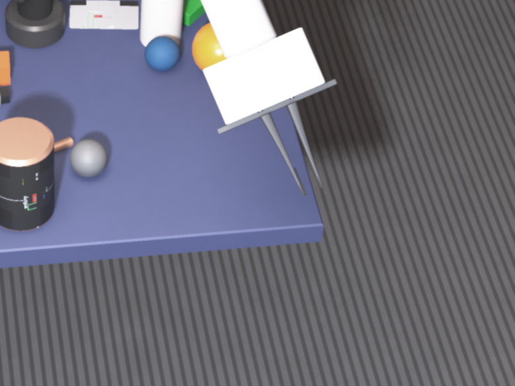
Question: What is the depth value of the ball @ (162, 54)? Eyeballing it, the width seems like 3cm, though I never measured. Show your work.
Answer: Actual size ~ 4.1 cm
Opposite edges: (149, 41), (174, 66)
Size in pixels = sqrt((174 - 149)**2 + (66 - 41)**2) = 35 px
Focal length ~ 1670 px
Distance = focal length * actual size / size in pixels = 1670 * 4.1 / 35 = 195.6 cm
